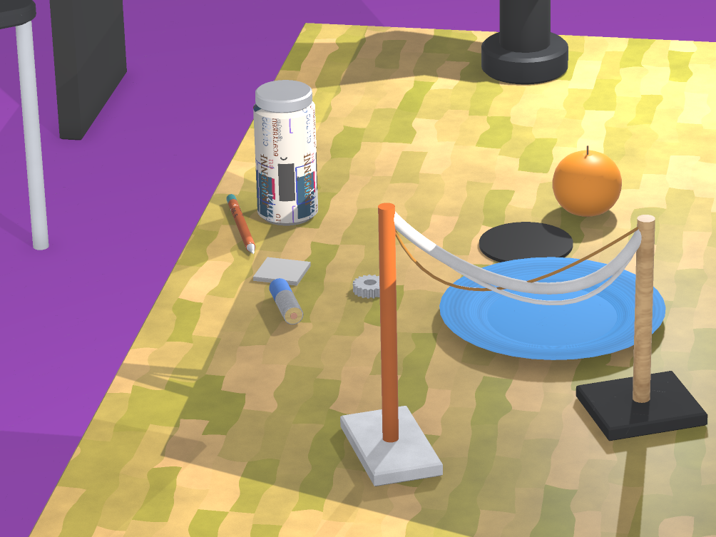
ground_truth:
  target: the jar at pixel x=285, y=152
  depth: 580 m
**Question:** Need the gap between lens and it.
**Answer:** Roughly 3.1 m. The 580 m figure must have the wrong number or unit.

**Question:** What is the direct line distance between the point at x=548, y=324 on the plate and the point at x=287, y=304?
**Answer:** My estimate is 0.27 m.

